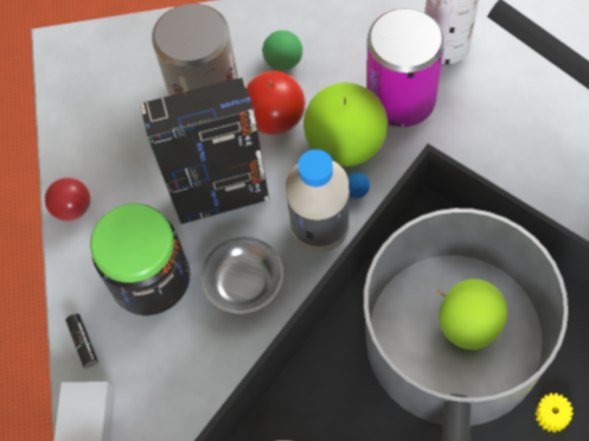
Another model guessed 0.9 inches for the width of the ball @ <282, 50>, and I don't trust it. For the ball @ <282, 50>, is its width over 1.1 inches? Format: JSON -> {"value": true}
